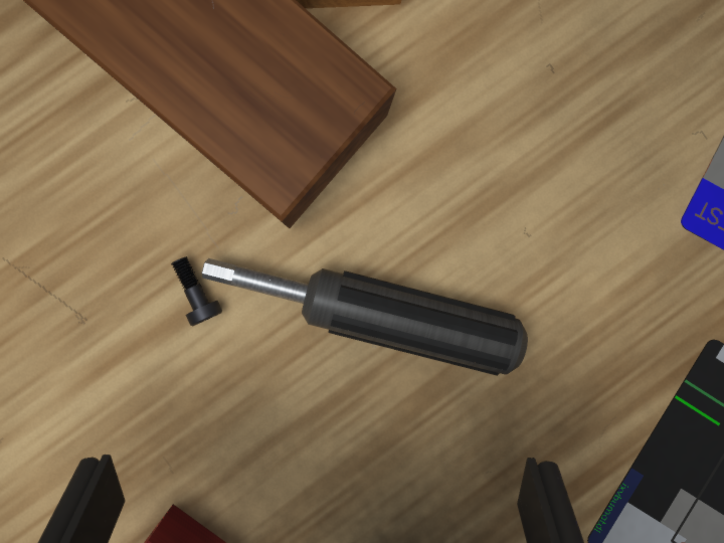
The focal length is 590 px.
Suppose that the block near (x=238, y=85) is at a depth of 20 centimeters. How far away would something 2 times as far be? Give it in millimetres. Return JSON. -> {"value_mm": 400}
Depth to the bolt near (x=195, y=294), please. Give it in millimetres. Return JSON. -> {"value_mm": 228}
